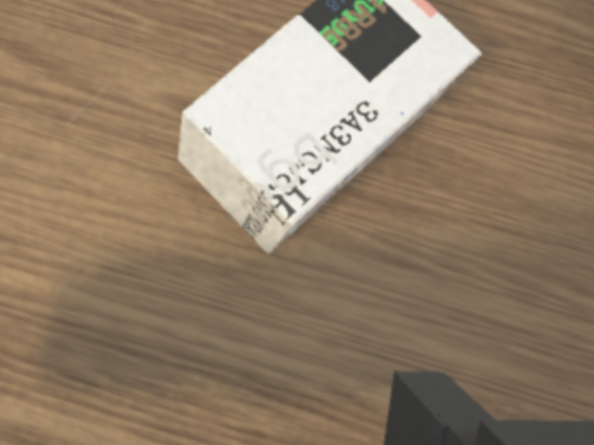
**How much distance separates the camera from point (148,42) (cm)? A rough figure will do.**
19cm

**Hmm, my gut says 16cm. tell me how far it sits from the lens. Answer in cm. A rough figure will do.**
19cm

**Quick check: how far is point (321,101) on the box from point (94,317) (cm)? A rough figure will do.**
9cm

